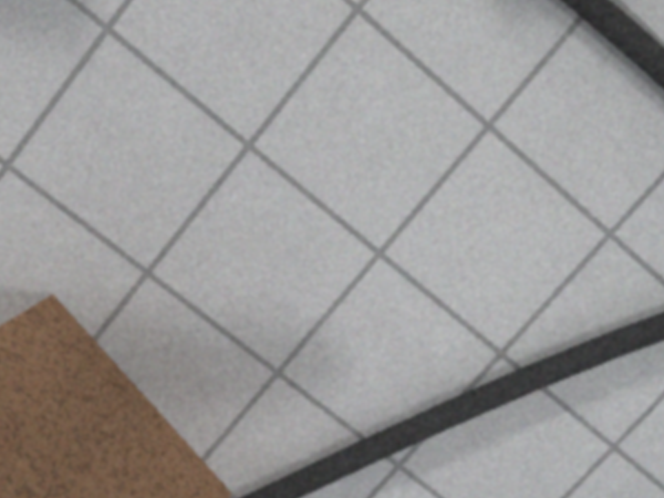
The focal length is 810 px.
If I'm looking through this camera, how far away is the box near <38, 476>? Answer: 15.7 centimetres
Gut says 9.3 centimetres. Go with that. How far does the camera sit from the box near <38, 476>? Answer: 15.7 centimetres
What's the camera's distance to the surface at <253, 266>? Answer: 20.4 centimetres
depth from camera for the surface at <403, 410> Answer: 20.9 centimetres
